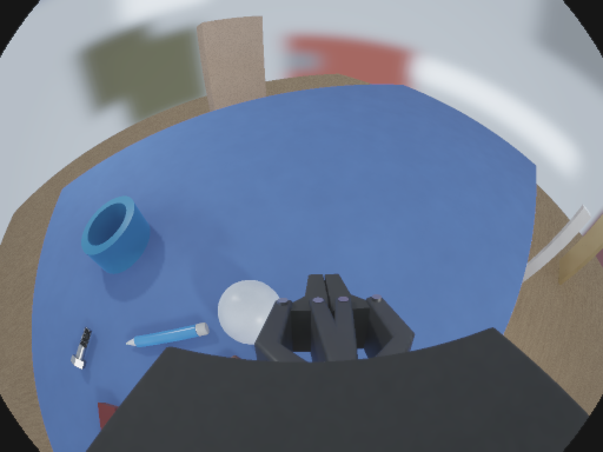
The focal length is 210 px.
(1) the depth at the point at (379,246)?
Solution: 25.1 cm
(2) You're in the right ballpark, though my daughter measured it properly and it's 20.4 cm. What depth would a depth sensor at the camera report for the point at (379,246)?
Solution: 20.4 cm
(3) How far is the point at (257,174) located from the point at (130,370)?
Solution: 26.7 cm
